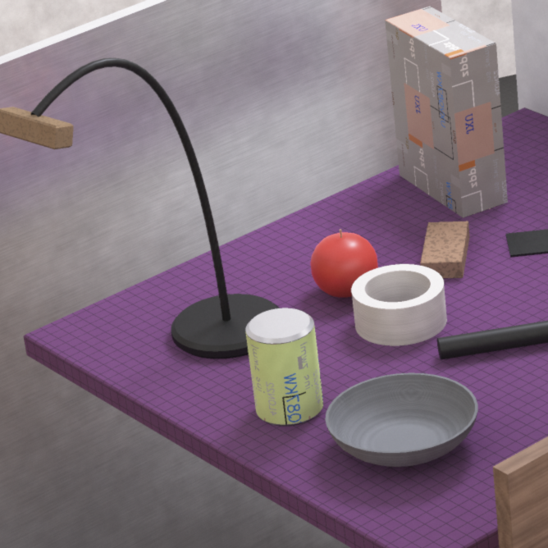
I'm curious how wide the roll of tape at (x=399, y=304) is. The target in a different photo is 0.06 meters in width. 0.1 meters
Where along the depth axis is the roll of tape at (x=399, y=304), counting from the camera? 2.95 meters
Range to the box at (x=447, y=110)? 3.17 meters
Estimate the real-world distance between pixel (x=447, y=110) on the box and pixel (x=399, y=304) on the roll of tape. 0.33 meters
